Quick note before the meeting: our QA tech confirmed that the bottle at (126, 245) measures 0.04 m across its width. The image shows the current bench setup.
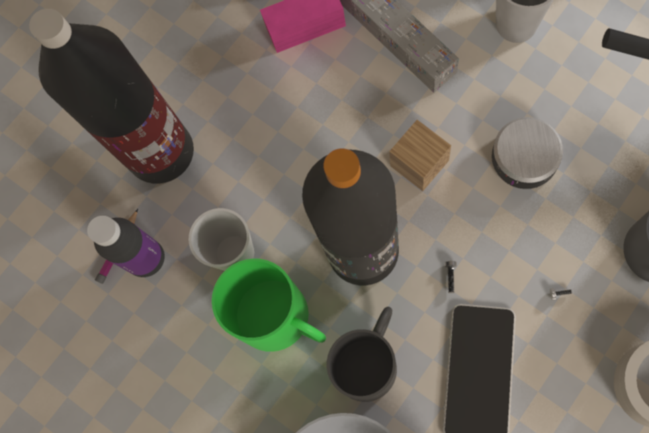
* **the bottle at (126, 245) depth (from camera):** 0.703 m.
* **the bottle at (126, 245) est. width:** 0.04 m.
